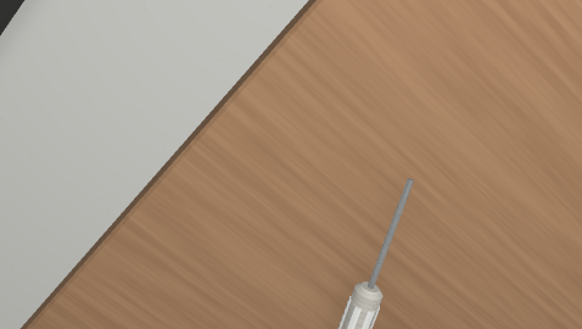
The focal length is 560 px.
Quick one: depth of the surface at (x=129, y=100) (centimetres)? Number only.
118.4
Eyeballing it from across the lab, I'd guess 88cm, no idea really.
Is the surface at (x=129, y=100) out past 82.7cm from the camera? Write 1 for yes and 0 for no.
1
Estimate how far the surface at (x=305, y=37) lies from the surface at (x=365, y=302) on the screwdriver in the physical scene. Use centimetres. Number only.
14
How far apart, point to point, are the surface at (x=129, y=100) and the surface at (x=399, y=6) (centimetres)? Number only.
101.2
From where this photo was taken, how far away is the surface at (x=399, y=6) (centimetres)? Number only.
25.5
